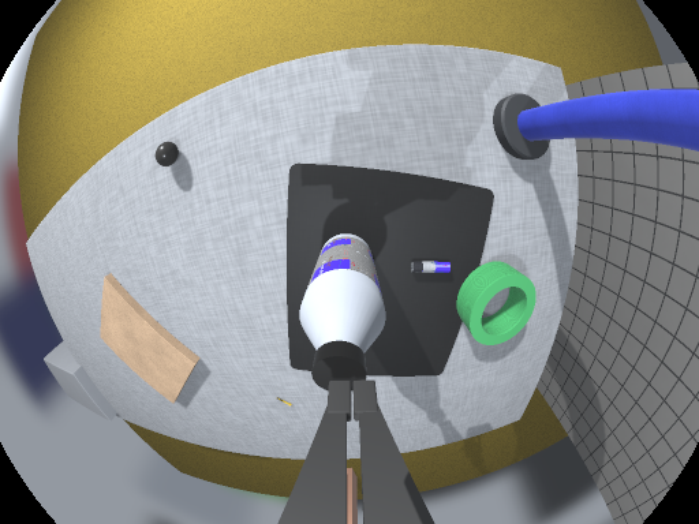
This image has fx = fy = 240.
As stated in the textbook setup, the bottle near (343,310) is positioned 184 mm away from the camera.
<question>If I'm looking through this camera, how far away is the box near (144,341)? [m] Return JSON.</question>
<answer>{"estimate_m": 0.426}</answer>
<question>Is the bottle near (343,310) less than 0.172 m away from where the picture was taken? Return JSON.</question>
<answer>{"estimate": false}</answer>
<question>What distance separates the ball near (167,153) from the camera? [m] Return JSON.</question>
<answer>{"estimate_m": 0.28}</answer>
